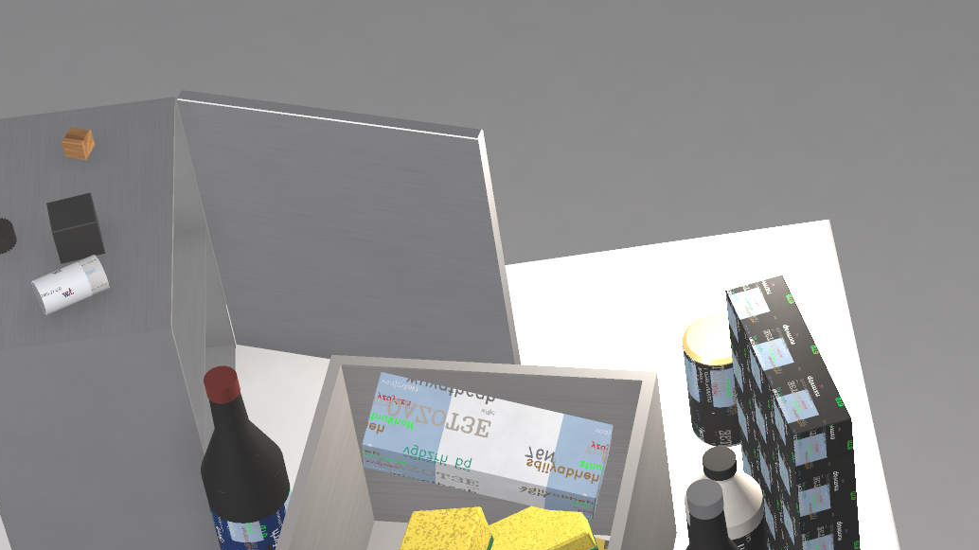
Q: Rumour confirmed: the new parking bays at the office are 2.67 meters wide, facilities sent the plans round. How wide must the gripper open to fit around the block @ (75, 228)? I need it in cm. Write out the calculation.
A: Distance ≈ 317.1 cm
Edge pixels: (52, 233), (99, 222)
Span in pixels = √((99 - 52)² + (233 - 222)²) = 48 px
Focal length ≈ 3550 px
True span = distance × span in pixels / focal length = 317.1 × 48 / 3550 = 4.3 cm
